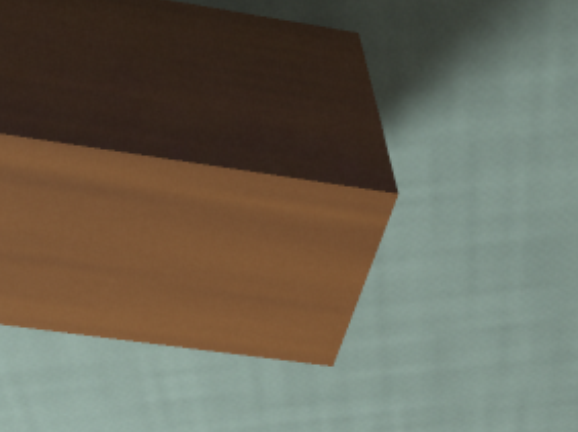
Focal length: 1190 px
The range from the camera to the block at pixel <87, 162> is 14.6 centimeters.
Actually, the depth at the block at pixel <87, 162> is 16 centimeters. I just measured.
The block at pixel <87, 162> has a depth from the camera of 16 centimeters.
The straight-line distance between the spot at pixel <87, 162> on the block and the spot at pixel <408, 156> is 7.8 centimeters.
